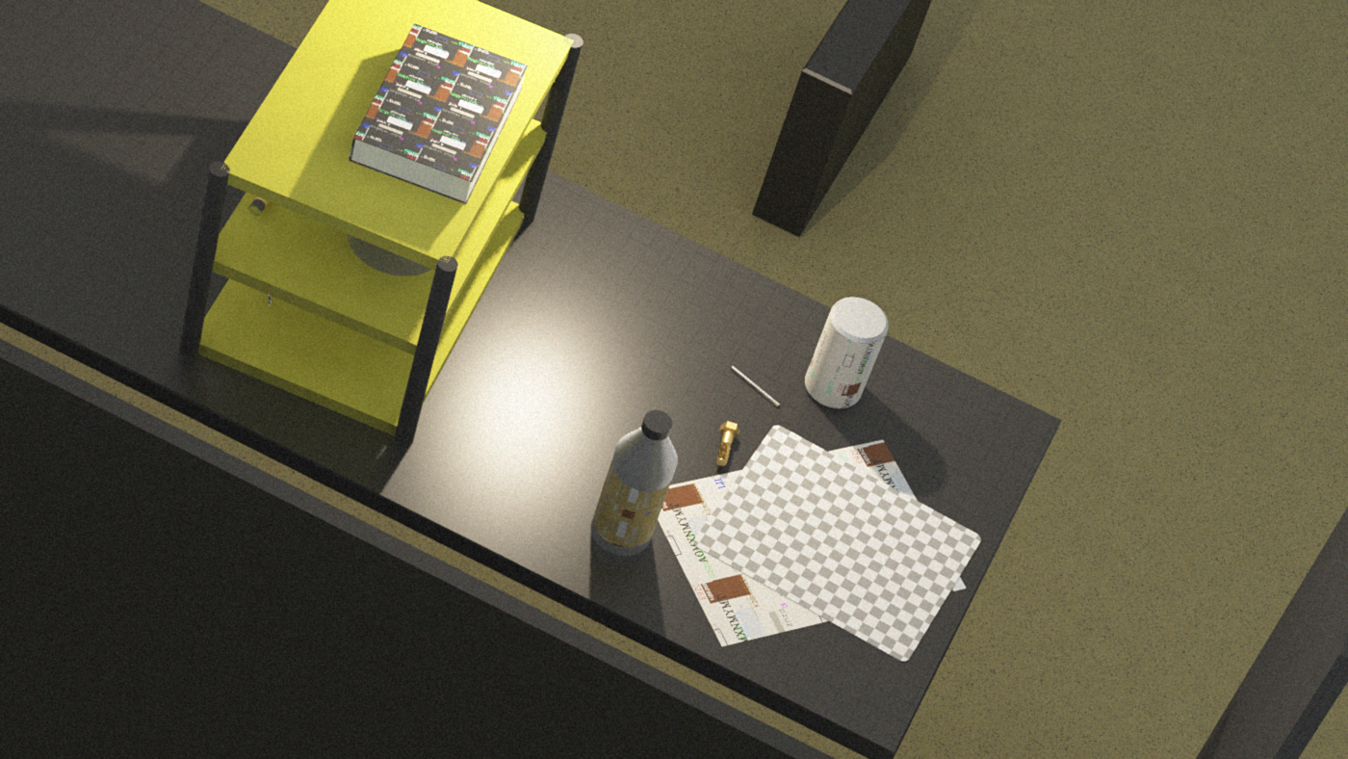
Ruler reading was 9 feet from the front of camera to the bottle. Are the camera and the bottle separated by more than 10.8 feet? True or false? False.
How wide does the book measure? 0.3 feet
